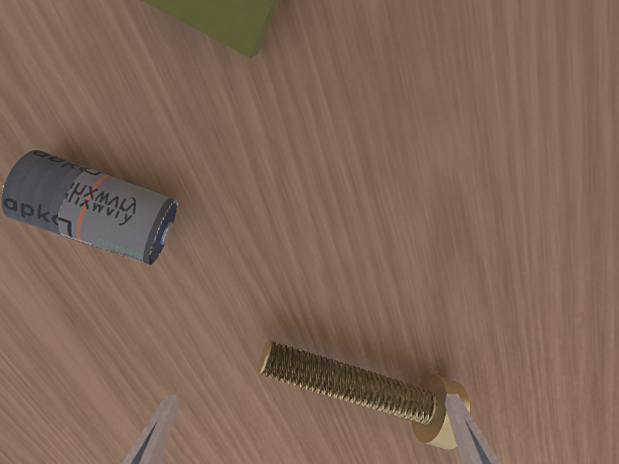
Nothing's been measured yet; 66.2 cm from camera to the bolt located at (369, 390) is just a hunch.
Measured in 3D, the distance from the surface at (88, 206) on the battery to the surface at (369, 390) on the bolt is 13.4 cm.
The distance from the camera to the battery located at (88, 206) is 13.7 cm.
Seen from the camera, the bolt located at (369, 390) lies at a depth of 18 cm.
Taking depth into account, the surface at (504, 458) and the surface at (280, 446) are 12.7 cm apart.
